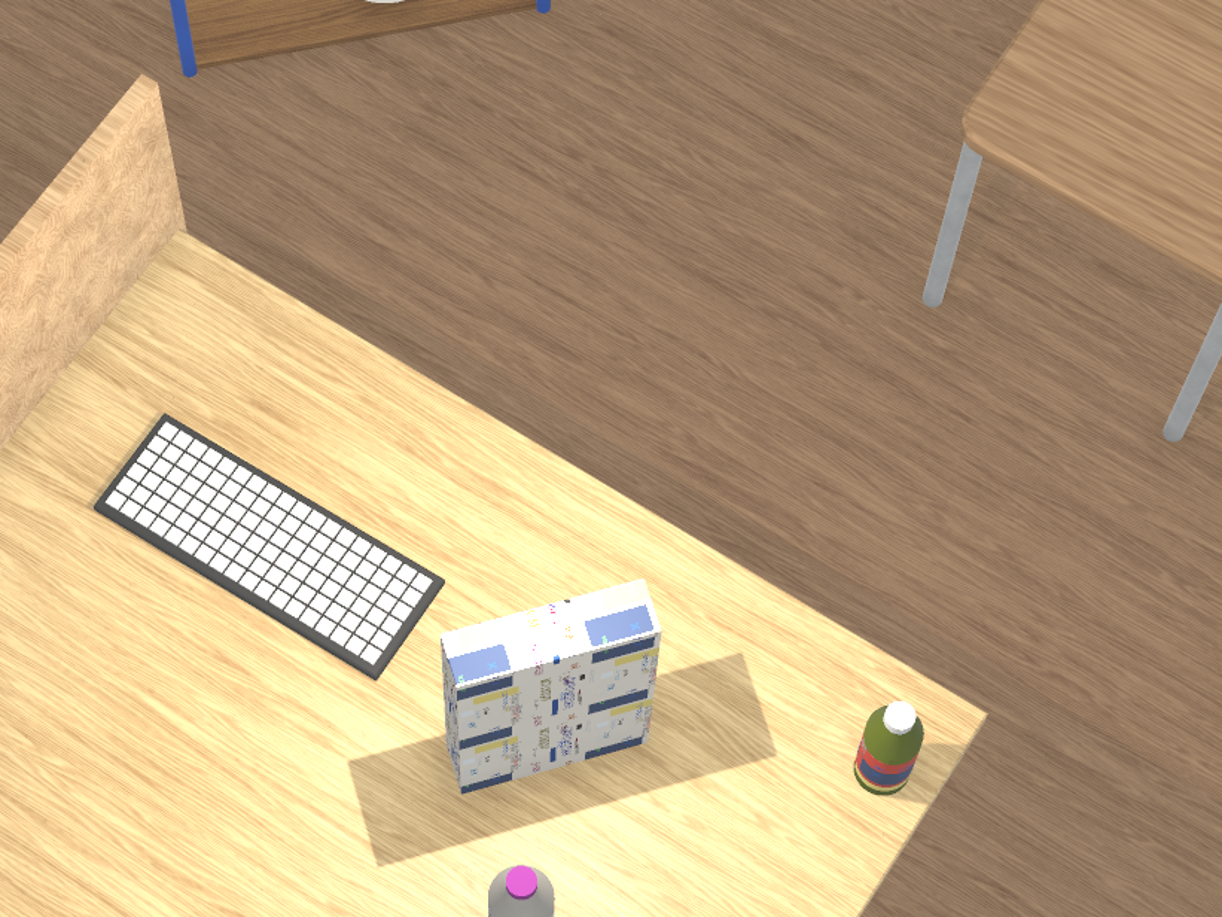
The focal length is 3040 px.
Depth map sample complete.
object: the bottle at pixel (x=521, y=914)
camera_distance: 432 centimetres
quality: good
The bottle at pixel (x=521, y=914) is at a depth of 432 centimetres.
